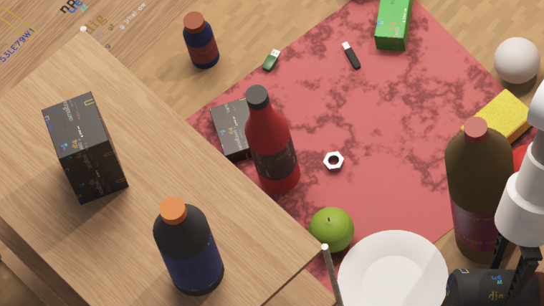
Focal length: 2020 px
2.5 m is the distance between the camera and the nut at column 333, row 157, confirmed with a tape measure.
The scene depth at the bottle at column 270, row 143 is 2.39 m.
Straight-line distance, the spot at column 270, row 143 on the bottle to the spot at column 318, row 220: 0.11 m.
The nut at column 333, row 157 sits 2.5 m from the camera.
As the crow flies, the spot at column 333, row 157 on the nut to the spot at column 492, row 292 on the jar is 0.37 m.
